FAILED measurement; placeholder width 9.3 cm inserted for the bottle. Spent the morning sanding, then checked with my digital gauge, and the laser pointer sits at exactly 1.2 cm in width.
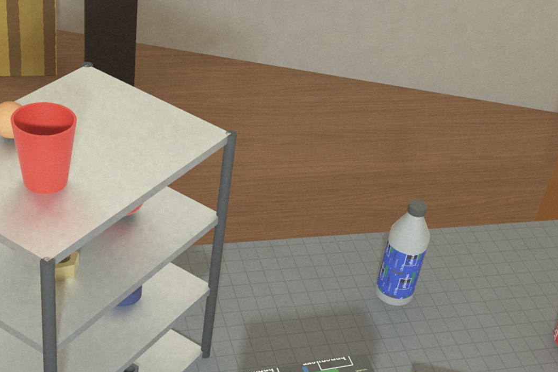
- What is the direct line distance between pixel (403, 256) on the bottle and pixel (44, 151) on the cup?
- ~69 cm
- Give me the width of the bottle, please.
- ~6.3 cm
